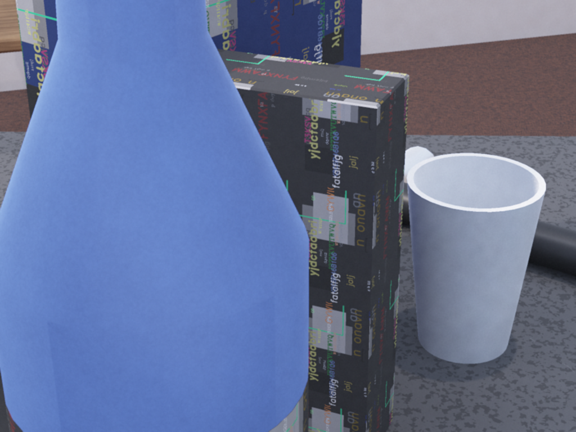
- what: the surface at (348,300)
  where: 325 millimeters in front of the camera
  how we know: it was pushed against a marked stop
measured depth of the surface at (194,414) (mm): 178
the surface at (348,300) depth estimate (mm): 325
